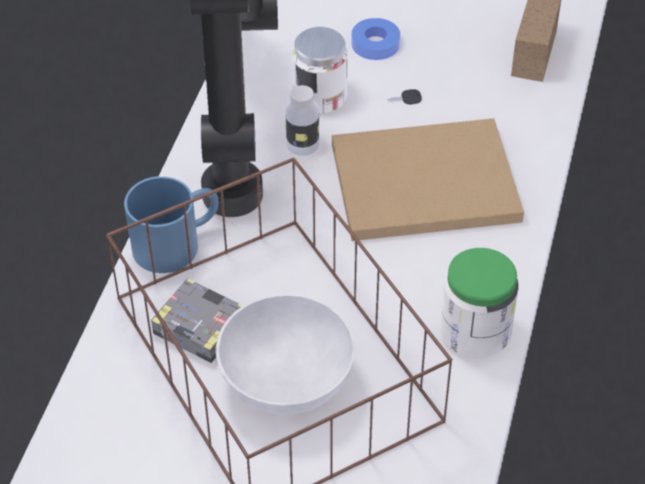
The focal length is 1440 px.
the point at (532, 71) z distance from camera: 2 meters
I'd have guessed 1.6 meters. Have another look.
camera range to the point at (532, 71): 2 meters
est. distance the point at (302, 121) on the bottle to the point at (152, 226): 0.3 meters
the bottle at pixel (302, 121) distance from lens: 1.9 meters
